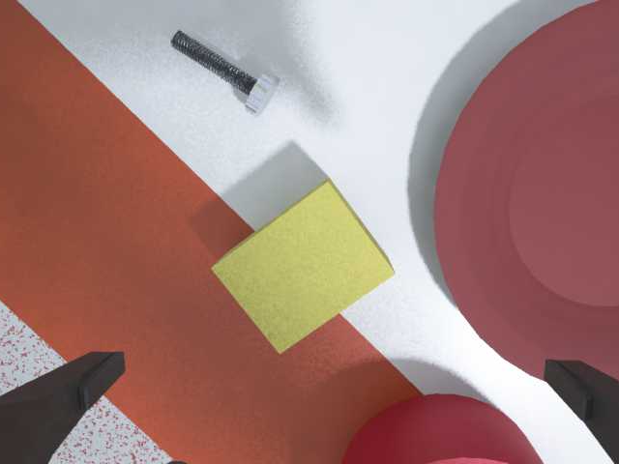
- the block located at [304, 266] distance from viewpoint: 188 millimeters
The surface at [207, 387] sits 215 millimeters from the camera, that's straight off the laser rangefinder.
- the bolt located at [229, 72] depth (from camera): 178 millimeters
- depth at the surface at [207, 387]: 215 millimeters
